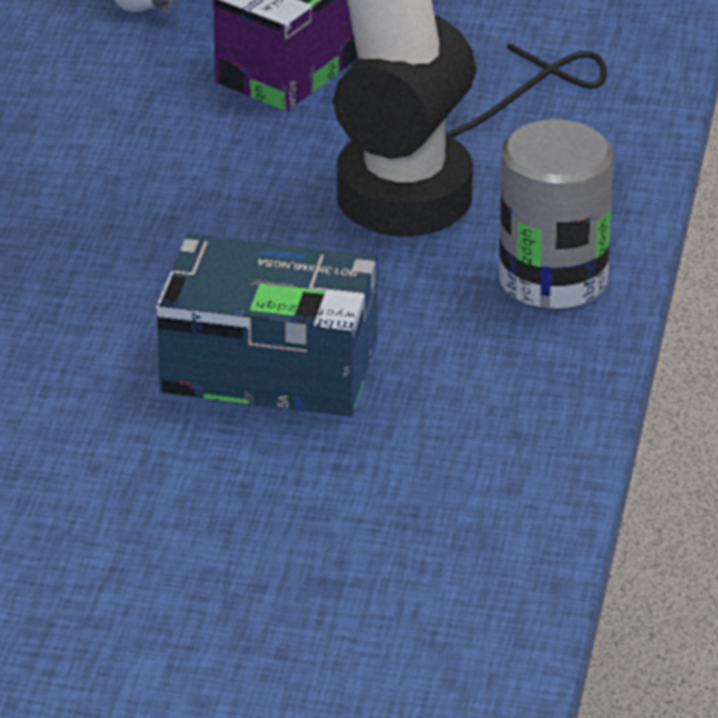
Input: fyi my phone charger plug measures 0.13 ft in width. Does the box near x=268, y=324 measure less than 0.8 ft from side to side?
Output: Yes
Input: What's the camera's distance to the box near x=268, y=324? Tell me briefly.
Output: Depth: 8.1 ft.
